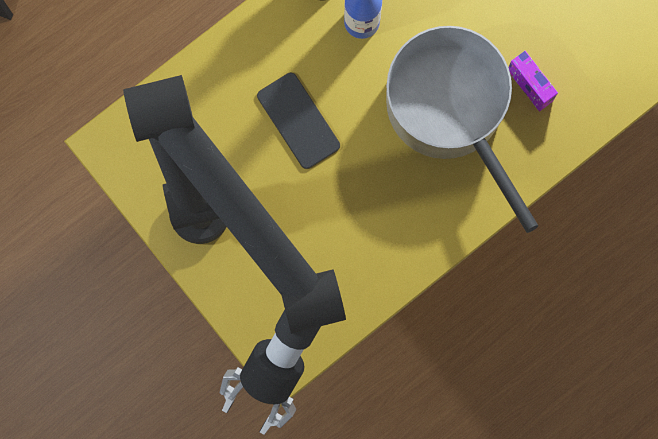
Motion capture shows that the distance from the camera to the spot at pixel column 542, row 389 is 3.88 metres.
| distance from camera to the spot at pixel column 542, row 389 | 3.88 metres. |
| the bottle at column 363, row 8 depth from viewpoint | 2.9 metres. |
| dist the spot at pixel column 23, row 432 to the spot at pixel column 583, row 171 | 1.32 metres. |
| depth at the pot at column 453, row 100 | 3.04 metres. |
